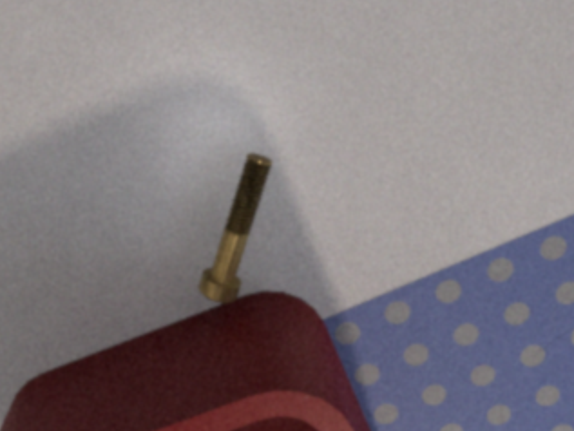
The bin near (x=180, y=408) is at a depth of 18.2 cm.
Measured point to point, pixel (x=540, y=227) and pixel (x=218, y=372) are 11 cm apart.
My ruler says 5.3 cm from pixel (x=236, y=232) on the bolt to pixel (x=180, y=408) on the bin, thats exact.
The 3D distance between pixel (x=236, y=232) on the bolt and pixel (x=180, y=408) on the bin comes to 5.3 cm.
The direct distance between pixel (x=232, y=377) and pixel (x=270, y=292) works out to 4.4 cm.
